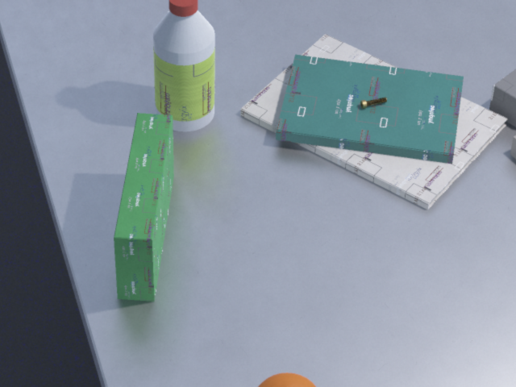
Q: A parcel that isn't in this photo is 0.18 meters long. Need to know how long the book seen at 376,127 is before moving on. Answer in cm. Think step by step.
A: Distance from the camera ≈ 166.3 cm
Opposite edges: (285, 97), (457, 120)
Span in the image = √((457 - 285)² + (120 - 97)²) = 174 px
Focal length ≈ 1540 px
True span = distance from the camera × span in the image / focal length = 166.3 × 174 / 1540 = 18.8 cm
